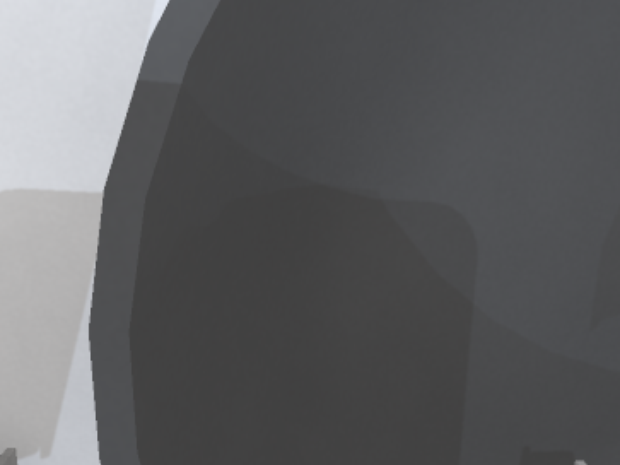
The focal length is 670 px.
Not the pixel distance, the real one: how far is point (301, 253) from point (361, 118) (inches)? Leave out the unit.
0.7
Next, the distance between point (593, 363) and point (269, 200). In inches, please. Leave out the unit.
2.2
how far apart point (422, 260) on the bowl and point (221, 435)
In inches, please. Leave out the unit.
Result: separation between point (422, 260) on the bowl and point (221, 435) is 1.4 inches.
1.4
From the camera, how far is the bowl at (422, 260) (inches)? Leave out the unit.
3.5
